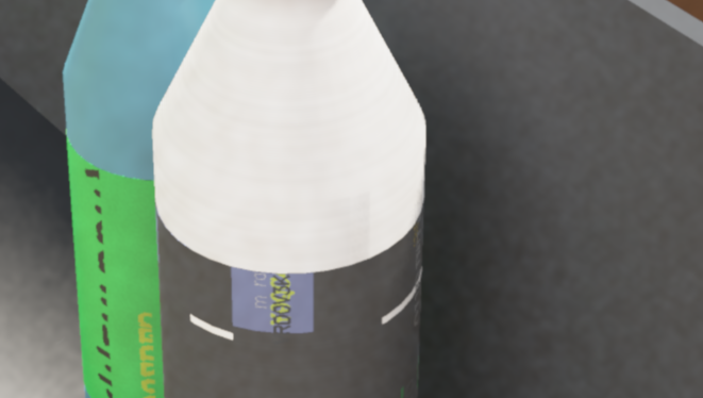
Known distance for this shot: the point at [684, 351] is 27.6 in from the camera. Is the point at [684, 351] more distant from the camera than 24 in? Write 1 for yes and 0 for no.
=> 1
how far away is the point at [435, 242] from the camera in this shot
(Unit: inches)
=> 31.2 in
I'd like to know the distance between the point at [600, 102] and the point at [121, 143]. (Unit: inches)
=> 6.2 in
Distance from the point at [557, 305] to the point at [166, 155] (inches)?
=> 5.3 in
